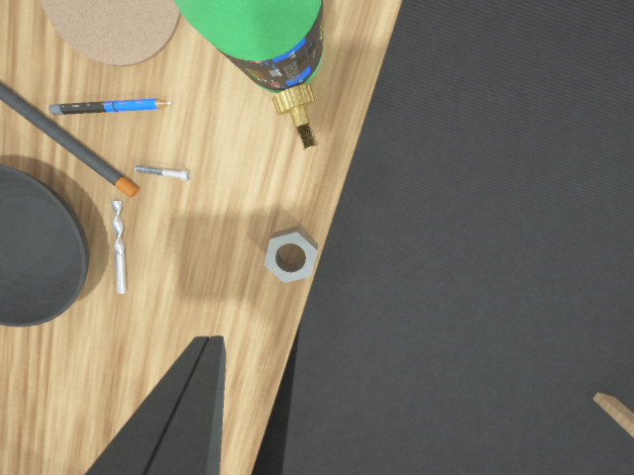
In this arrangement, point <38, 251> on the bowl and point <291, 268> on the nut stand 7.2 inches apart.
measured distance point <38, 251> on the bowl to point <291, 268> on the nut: 7.2 inches
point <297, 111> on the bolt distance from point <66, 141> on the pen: 5.9 inches
